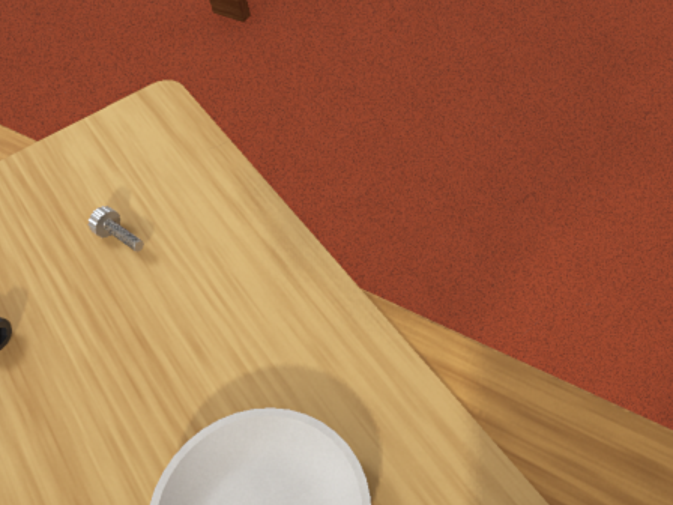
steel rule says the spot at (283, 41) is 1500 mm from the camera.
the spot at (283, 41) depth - 1500 mm
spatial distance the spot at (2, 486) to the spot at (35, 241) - 101 mm
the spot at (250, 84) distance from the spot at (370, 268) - 511 mm
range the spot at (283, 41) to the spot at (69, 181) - 1256 mm
